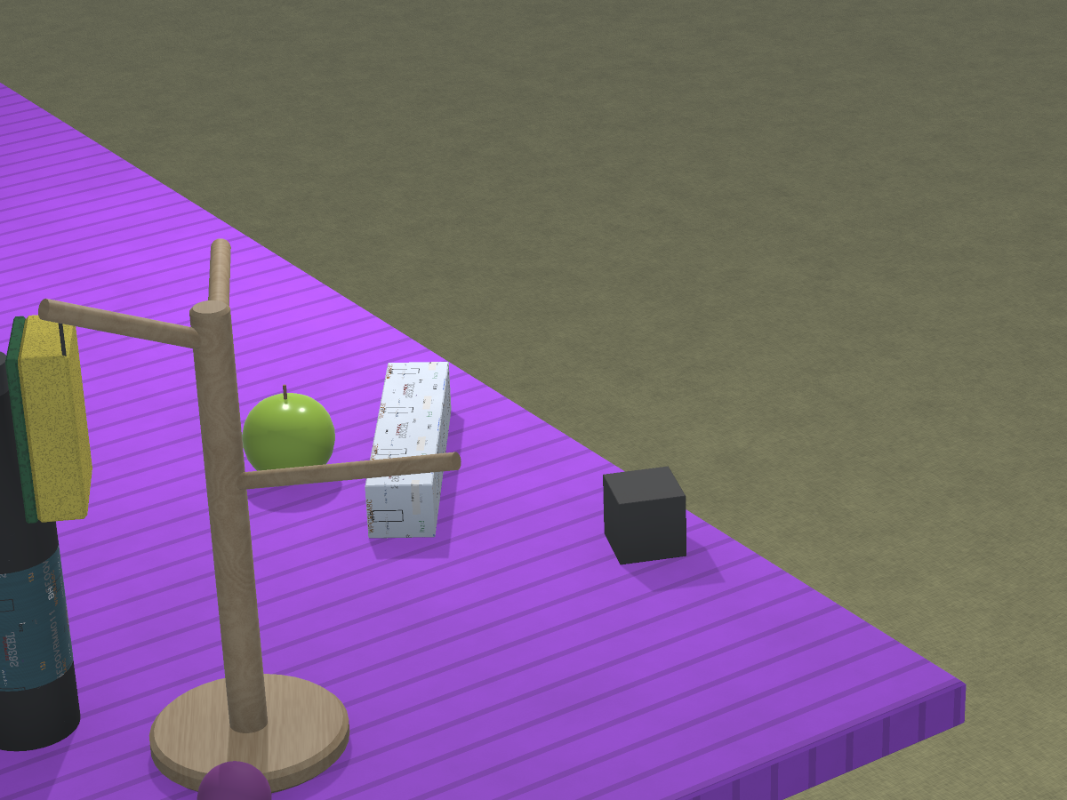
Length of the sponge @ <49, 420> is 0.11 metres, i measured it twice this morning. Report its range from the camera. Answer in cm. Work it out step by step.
Physical span = 11.0 cm (from the question)
Edge pixels: (37, 315), (61, 520)
Span in the image = √((61 − 37)² + (520 − 315)²) = 206 px
Focal length ≈ 2580 px
Distance from the camera = focal length × physical span ÷ span in the image = 2580 × 11.0 ÷ 206 = 137.8 cm
